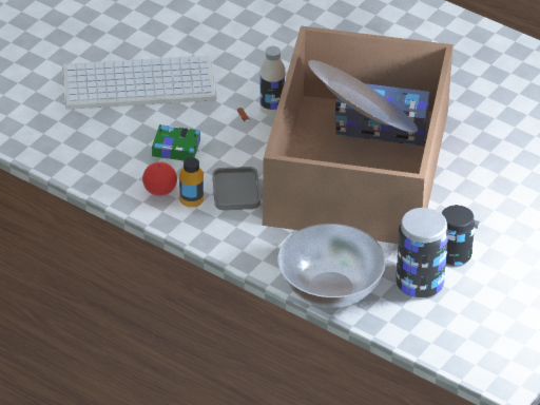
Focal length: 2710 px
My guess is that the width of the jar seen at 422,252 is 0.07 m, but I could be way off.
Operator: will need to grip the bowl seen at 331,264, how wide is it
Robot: About 0.19 m.
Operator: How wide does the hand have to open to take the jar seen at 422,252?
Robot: About 0.09 m.
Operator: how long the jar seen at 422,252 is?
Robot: About 0.17 m.
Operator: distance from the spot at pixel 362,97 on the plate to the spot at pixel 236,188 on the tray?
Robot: About 0.3 m.
